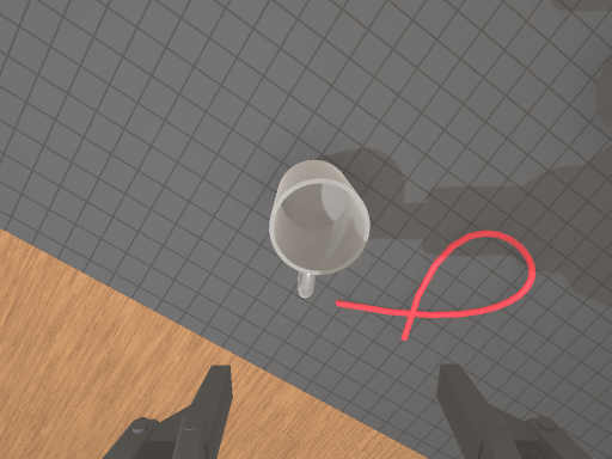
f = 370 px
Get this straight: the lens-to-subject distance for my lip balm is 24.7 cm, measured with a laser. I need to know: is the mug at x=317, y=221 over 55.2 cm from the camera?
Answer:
No
